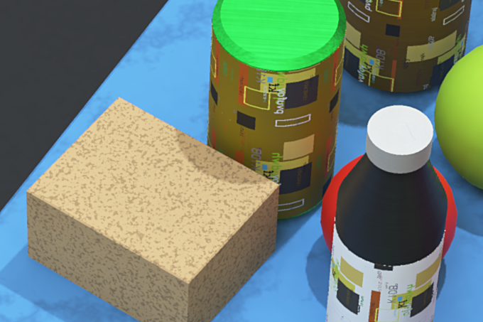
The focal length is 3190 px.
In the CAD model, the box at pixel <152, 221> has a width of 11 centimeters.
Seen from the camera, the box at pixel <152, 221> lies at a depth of 151 centimeters.
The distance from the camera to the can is 149 centimeters.
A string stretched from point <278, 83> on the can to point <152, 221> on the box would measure 9 centimeters.
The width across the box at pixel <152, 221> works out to 11 centimeters.
